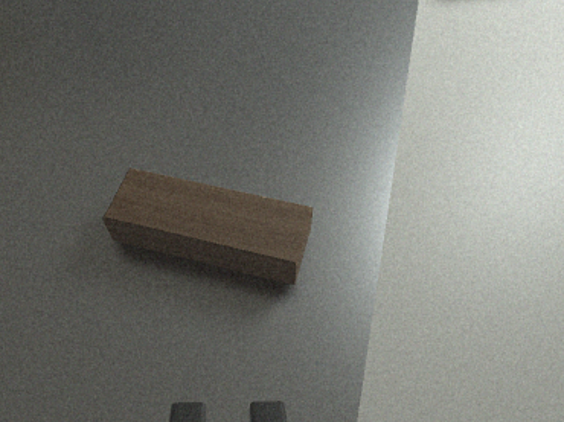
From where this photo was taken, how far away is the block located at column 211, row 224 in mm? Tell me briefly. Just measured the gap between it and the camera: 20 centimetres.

200 mm.

